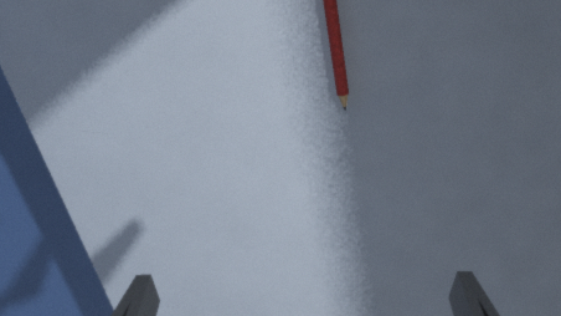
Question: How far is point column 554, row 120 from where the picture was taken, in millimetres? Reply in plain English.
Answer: Depth: 307 millimeters.

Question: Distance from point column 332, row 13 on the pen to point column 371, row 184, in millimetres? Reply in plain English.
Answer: roughly 137 millimeters

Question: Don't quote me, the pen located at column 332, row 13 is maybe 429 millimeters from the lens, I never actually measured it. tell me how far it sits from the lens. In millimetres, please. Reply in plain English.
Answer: Maybe 287 millimeters.

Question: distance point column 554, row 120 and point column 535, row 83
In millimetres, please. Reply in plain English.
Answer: It comes to 32 millimeters.

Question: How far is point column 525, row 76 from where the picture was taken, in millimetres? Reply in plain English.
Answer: Its depth is about 296 millimeters.

